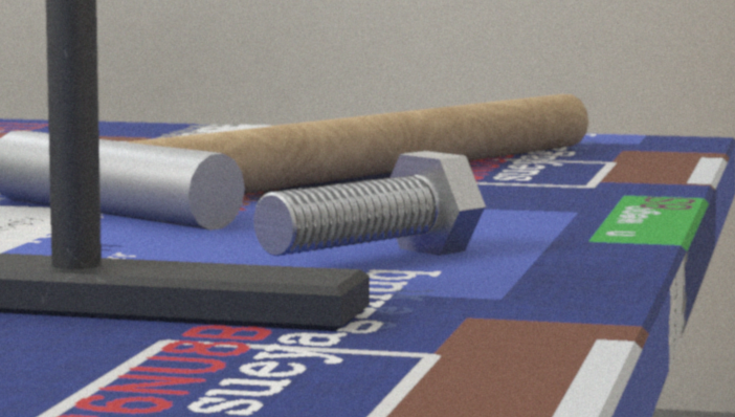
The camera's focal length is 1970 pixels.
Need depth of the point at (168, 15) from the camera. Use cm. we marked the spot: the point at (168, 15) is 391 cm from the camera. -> 391 cm
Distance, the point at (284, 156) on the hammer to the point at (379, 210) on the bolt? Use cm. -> about 20.5 cm
